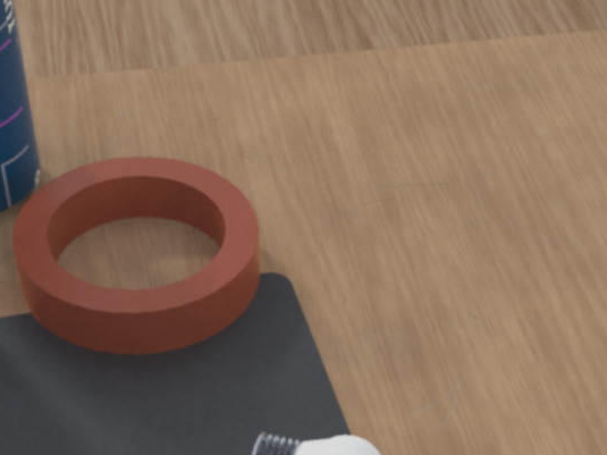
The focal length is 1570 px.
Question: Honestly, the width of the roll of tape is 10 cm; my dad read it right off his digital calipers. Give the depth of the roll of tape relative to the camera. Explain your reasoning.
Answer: Real span = 10.0 cm, as given
Edges: (15, 255), (259, 255)
Apparent span = 259 - 15 = 244 px
Distance = focal length × real span / apparent span = 1570 × 10.0 / 244 = 64.3 cm
